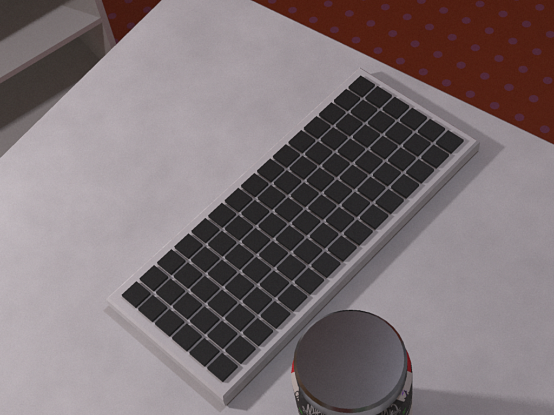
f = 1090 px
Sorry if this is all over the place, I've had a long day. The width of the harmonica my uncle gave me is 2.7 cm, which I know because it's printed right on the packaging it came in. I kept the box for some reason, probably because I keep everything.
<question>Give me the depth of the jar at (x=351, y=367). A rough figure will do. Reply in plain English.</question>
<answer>68 cm.</answer>
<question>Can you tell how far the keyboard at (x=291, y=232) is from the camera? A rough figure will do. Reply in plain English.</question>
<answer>86 cm, roughly.</answer>
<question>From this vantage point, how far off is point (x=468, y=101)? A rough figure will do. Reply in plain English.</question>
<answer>That's 196 cm.</answer>
